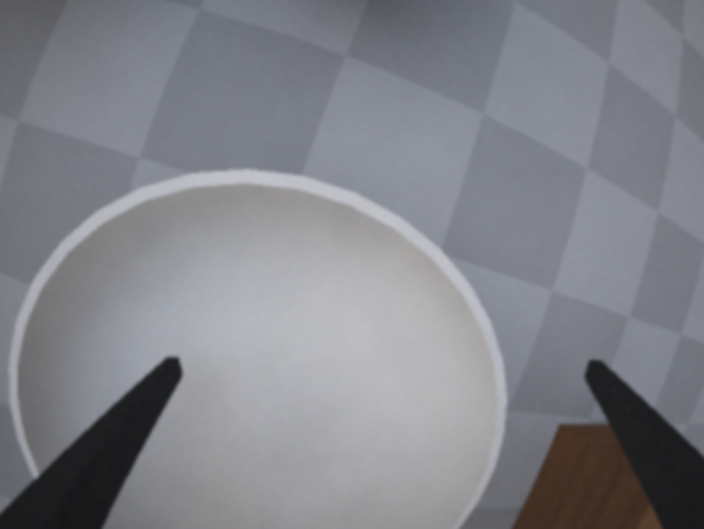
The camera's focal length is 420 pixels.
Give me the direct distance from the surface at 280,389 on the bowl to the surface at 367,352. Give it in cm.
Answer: Somewhere around 3.3 cm.
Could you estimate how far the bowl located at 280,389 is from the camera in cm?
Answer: 13.8 cm from the camera.
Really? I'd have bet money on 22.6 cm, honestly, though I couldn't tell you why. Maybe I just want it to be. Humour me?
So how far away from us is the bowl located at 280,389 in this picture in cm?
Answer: Depth: 13.8 cm.
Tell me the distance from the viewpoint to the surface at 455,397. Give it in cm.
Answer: The camera is 12.7 cm from the surface at 455,397.
